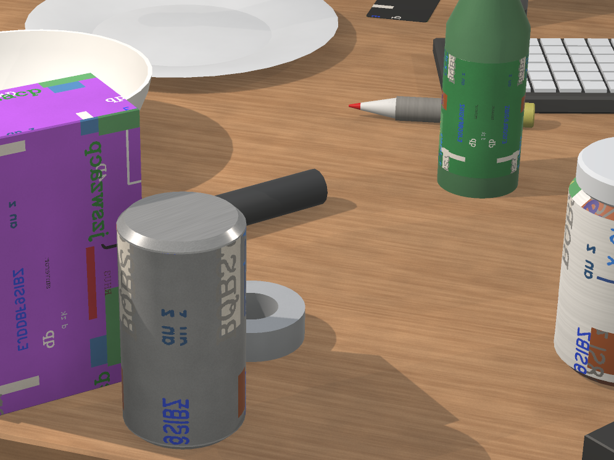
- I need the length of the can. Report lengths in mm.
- 134 millimeters
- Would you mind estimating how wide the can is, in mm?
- 65 millimeters
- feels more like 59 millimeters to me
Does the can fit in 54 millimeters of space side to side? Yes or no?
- No
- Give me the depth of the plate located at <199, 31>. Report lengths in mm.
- 1459 millimeters
